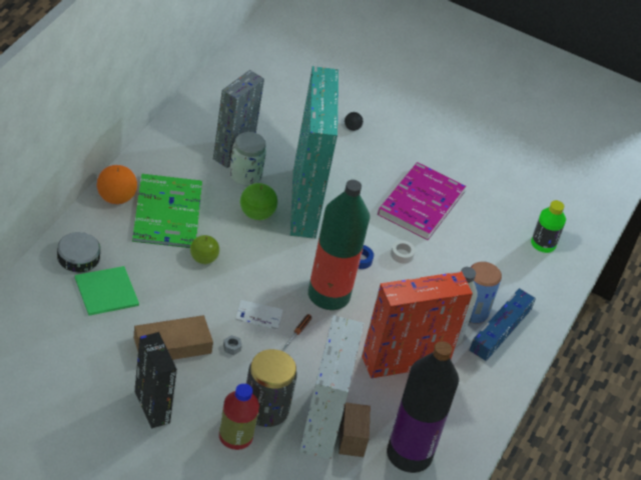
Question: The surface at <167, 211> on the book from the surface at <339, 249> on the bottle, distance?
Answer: 43 cm

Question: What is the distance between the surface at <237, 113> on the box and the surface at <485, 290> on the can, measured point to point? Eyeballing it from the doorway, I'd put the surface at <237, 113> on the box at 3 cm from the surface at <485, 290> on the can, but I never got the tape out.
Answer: 64 cm

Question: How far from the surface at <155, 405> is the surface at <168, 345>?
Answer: 17 cm

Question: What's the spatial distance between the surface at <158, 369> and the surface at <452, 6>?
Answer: 151 cm

